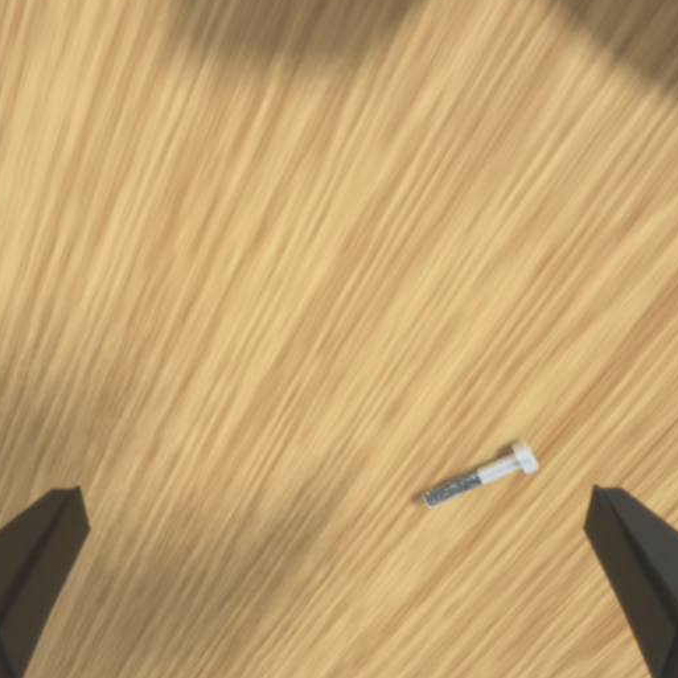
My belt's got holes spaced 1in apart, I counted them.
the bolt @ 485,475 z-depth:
7in
